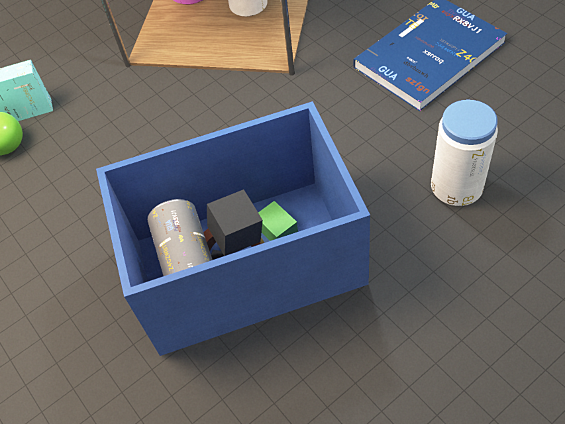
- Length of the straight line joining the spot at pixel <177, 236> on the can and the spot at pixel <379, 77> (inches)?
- ~19 inches
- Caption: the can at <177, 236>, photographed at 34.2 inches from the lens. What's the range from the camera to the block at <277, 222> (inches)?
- ~38.4 inches
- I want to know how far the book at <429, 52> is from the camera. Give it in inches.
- ~45.8 inches
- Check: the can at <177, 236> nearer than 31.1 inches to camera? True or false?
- False
